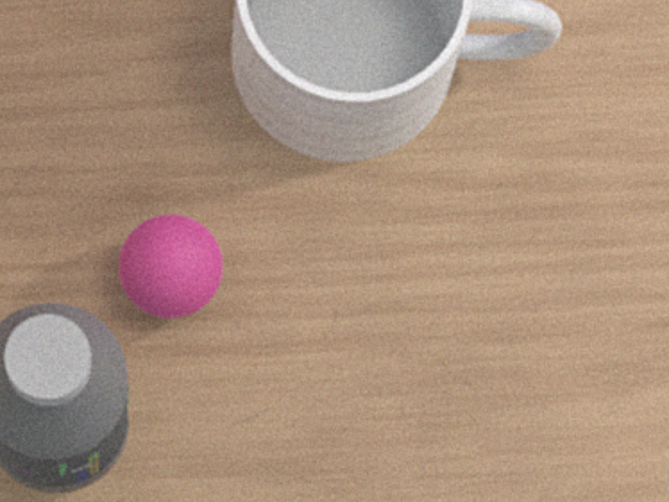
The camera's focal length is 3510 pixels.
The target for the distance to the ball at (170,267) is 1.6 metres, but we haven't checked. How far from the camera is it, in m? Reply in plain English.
Somewhere near 1.31 metres.
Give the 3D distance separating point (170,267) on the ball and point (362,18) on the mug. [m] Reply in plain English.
My estimate is 0.14 metres.
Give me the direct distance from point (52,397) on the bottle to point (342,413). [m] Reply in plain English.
That's roughly 0.16 metres.
